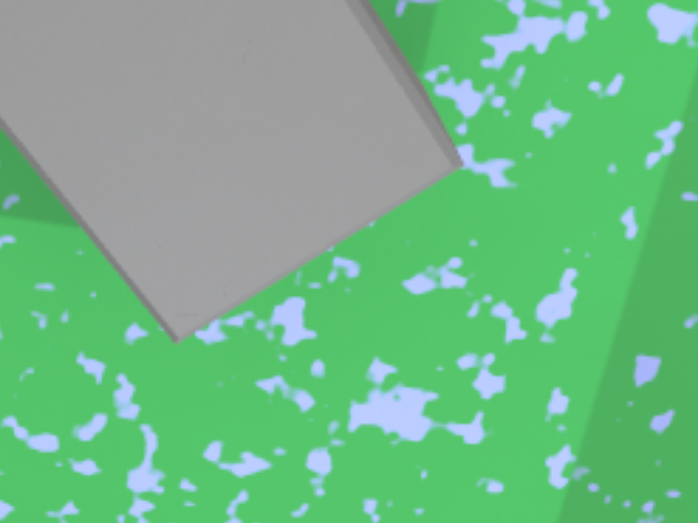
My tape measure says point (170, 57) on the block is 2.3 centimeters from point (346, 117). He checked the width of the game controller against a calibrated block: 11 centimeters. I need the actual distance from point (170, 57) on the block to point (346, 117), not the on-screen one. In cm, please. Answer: That's given as 2.3 centimeters.
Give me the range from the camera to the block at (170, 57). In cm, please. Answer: The camera is 17 centimeters from the block at (170, 57).
